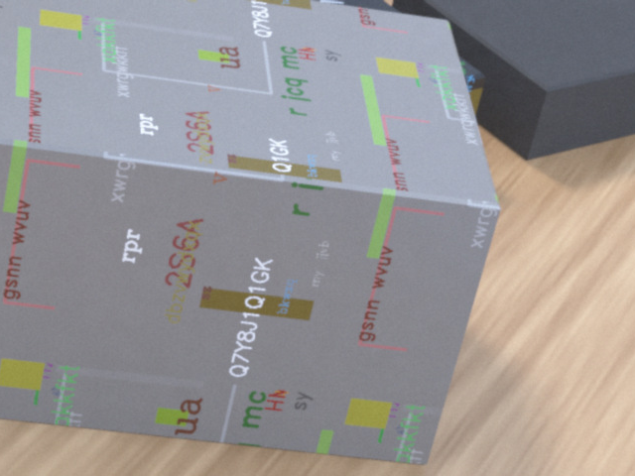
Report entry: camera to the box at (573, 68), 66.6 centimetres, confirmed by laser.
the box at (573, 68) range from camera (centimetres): 66.6
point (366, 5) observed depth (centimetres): 66
